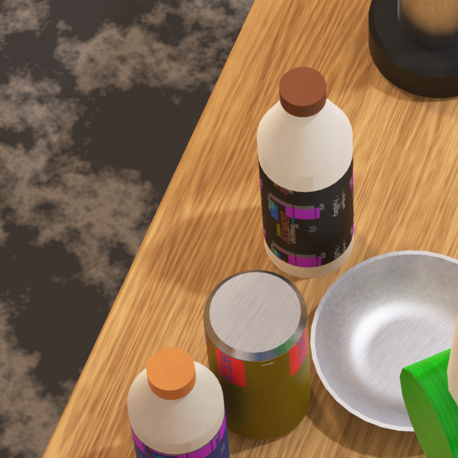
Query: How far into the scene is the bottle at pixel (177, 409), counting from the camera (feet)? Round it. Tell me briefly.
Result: I'd say 5 feet.
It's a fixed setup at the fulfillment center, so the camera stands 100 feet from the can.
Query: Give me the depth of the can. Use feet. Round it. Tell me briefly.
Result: That 100 feet doesn't fit this picture. I'd estimate 5 feet.
